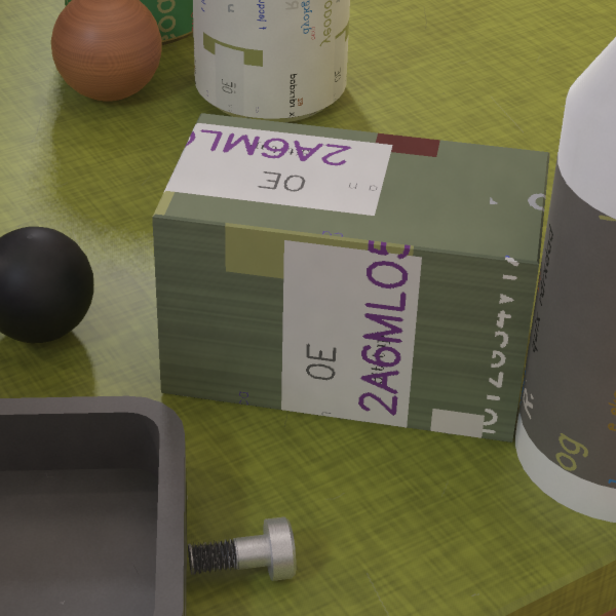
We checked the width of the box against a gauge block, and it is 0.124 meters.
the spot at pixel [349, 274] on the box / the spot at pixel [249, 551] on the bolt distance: 0.095 meters
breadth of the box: 0.124 meters
